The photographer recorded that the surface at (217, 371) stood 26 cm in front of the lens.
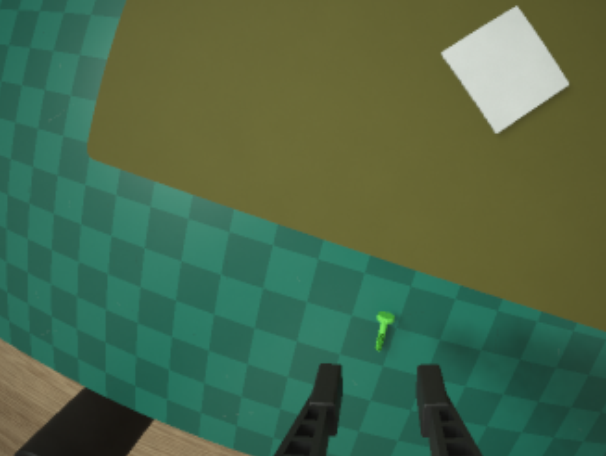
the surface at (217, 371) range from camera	26 cm.
